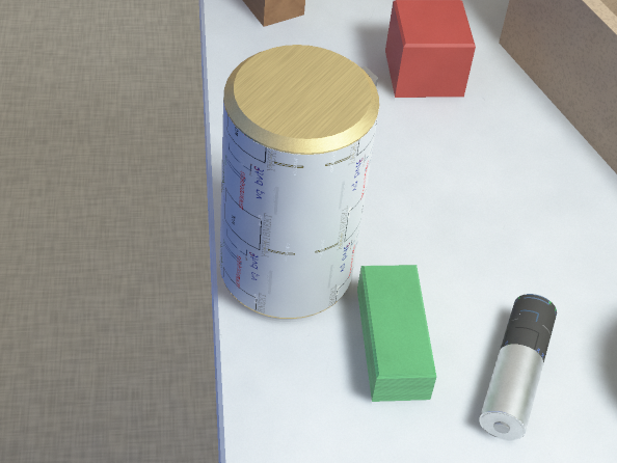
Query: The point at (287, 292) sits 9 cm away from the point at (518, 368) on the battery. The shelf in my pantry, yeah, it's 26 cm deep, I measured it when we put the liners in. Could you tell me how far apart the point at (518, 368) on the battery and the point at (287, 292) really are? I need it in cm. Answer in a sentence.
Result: A string stretched from the point at (518, 368) on the battery to the point at (287, 292) would measure 9 cm.
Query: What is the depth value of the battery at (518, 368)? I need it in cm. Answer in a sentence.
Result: Seen from the camera, the battery at (518, 368) lies at a depth of 42.1 cm.
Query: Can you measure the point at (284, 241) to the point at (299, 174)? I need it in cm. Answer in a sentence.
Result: The segment joining the point at (284, 241) and the point at (299, 174) has a length of 3.5 cm.
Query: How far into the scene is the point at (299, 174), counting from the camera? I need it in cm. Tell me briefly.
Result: The depth of the point at (299, 174) is 38.2 cm.
